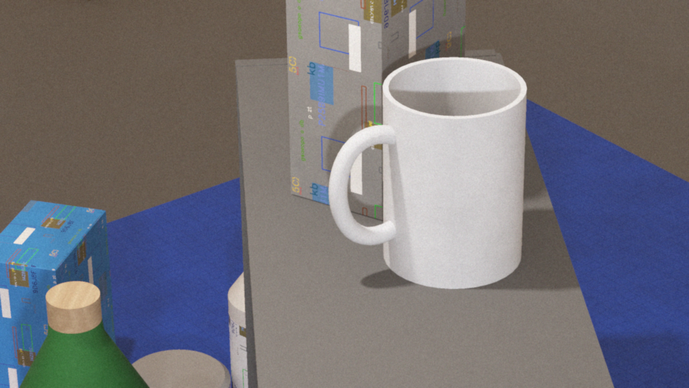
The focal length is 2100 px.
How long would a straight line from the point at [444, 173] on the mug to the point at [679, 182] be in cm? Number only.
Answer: 87.2
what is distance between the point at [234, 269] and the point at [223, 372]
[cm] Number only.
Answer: 21.9
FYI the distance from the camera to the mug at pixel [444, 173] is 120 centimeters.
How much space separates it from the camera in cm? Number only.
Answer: 120
